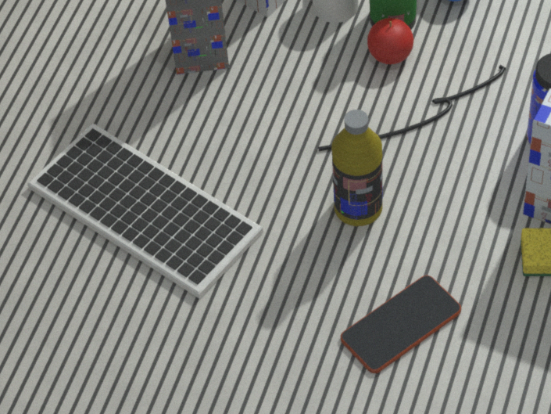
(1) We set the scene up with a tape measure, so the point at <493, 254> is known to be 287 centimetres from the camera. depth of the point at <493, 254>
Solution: 287 centimetres
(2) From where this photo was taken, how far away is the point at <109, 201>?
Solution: approximately 296 centimetres
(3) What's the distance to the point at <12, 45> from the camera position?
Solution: approximately 322 centimetres
